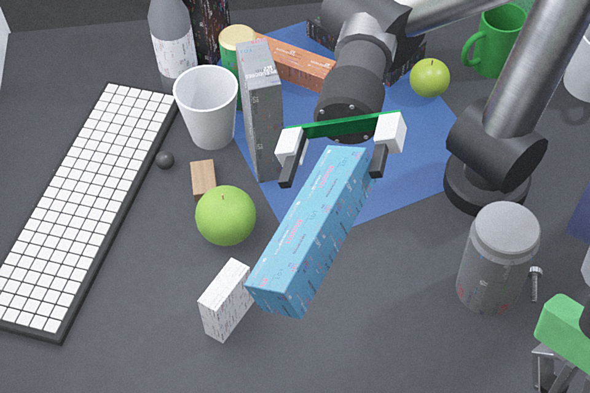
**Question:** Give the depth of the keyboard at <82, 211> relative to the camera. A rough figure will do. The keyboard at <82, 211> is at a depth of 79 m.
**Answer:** I think there's been a mix-up: it looks like 1.08 m, not 79 m.

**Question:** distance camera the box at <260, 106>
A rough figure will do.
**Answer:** Approx. 1 m.

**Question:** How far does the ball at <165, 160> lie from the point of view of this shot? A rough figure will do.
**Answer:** Approx. 1.13 m.

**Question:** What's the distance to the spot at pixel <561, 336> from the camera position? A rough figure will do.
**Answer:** Approx. 0.7 m.

